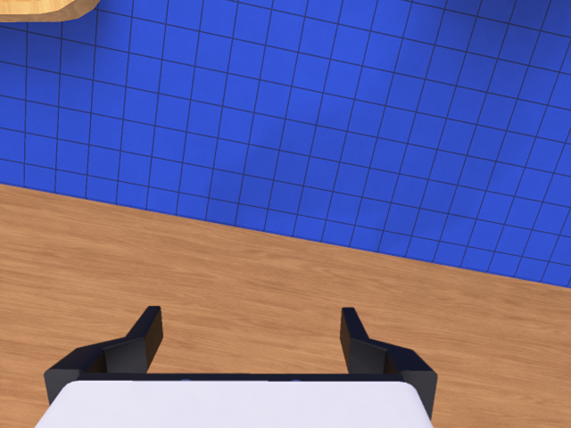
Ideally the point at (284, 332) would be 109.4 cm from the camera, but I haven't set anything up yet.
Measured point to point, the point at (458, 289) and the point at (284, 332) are 47.6 cm apart.
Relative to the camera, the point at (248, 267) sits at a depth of 104.1 cm.
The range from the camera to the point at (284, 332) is 109.3 cm.
